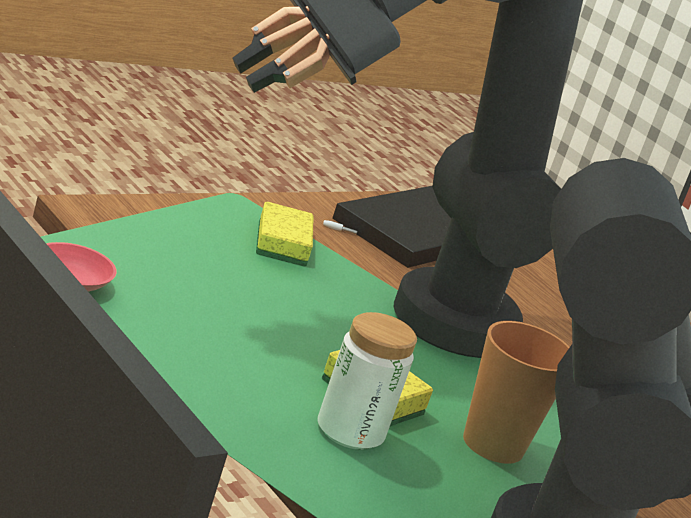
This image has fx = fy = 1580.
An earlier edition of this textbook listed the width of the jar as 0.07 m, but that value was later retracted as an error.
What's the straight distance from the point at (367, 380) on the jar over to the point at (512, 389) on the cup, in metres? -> 0.14 m
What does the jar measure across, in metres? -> 0.06 m
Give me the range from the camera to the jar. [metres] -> 1.36 m
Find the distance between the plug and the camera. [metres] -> 1.8 m
